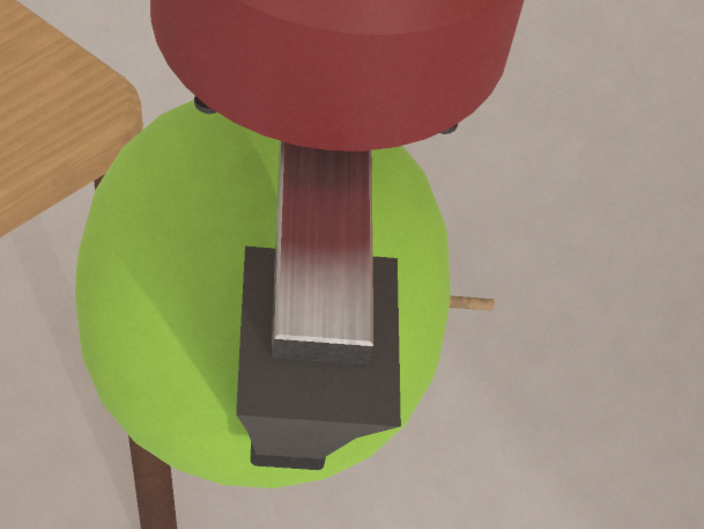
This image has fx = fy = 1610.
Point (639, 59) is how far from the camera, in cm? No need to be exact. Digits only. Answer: 171
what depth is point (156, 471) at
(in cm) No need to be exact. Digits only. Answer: 117
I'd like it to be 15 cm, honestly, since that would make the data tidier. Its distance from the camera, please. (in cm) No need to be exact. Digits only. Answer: 117
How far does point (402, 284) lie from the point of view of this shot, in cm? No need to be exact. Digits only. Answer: 30
